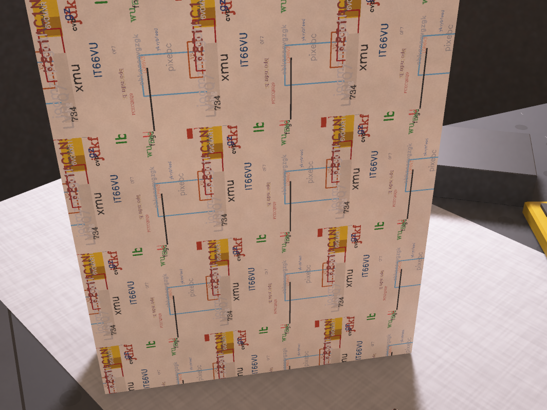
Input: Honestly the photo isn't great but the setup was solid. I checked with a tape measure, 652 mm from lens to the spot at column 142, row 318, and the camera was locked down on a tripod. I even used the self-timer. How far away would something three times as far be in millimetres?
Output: 1956 mm
